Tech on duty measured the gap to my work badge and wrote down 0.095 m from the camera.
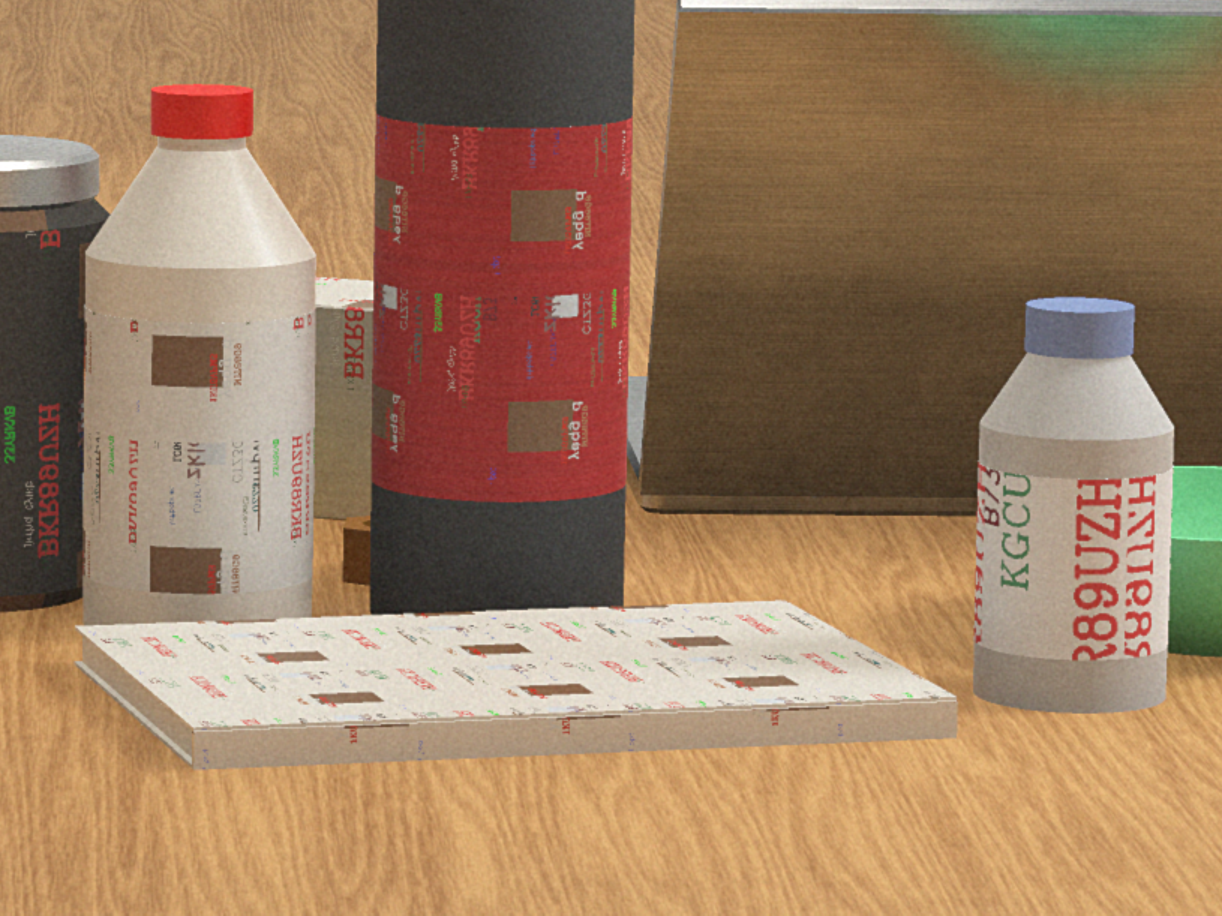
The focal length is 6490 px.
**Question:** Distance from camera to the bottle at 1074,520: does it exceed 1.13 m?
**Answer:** yes

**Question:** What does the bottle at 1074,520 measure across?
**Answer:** I'd put it at 0.05 m.

